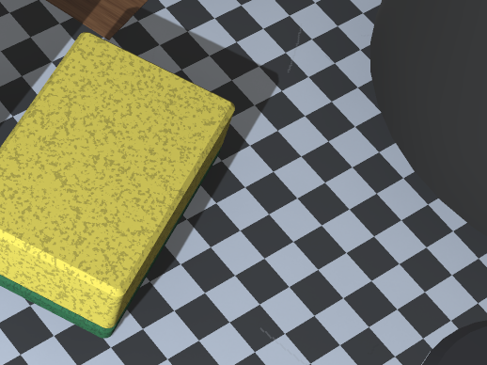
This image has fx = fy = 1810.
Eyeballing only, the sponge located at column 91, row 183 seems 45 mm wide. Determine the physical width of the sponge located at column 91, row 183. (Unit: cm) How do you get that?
Depth ≈ 66.4 cm
Opposite edges: (10, 133), (173, 229)
Size in the image = √((173 − 10)² + (229 − 133)²) = 189 px
Actual size = depth × size in the image ÷ focal length = 66.4 × 189 ÷ 1810 = 6.9 cm
